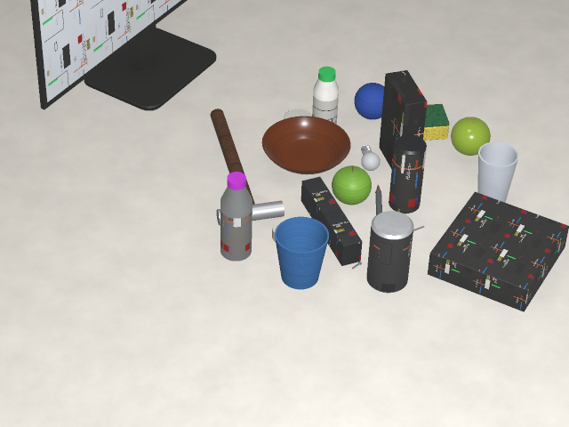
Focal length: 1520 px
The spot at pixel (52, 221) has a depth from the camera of 2.5 m.
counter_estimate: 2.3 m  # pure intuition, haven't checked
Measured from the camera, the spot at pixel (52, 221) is 2.5 m away.
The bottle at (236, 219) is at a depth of 2.4 m.
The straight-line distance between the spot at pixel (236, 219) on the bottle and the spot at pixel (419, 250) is 0.3 m.
